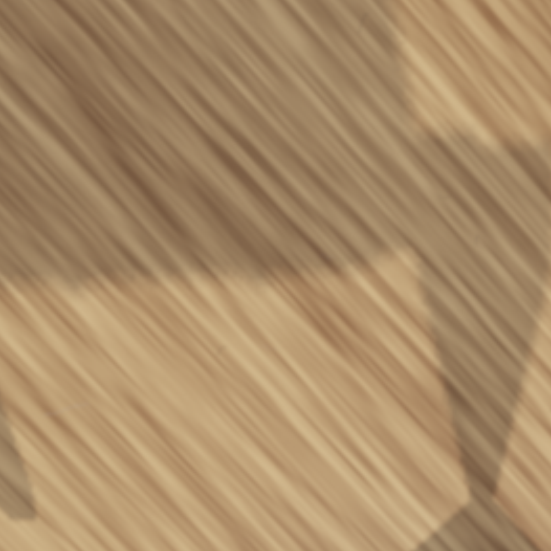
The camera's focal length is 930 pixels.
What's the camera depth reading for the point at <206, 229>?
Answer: About 19.4 cm
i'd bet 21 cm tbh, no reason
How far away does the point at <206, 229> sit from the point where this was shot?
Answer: About 19.4 cm
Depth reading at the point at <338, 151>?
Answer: About 19.2 cm
